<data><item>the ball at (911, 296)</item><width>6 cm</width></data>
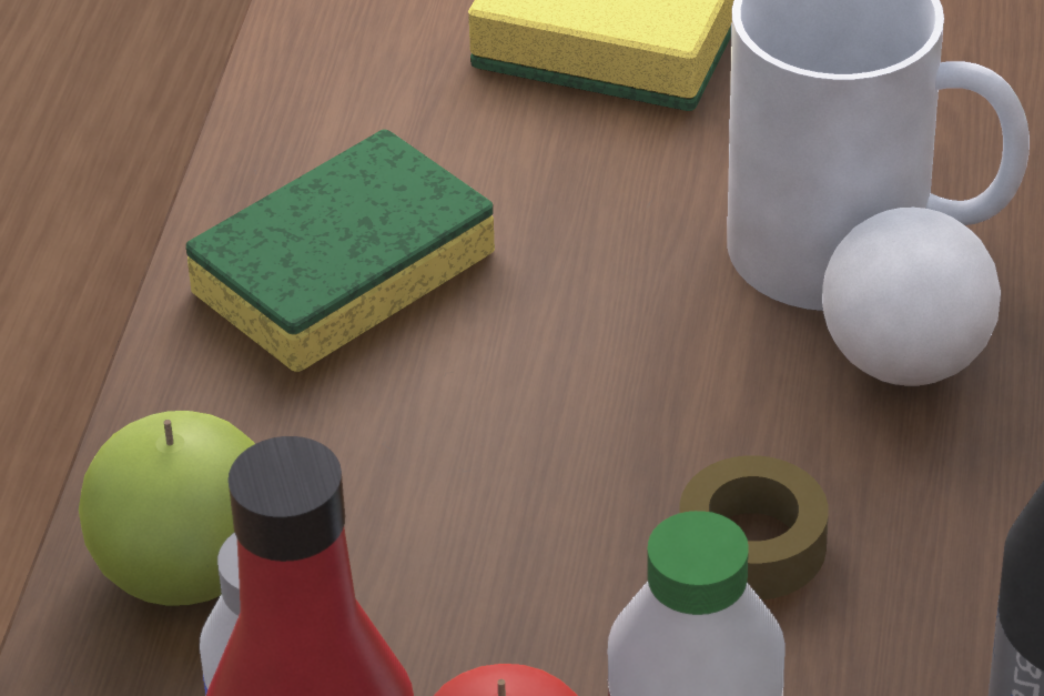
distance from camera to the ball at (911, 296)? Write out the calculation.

Physical size = 6.0 cm (given)
Edges: (822, 296), (1000, 296)
Size in pixels = 1000 - 822 = 178 px
Focal length ≈ 3180 px
Depth = focal length · physical size / size in pixels = 3180 · 6.0 / 178 = 107.2 cm
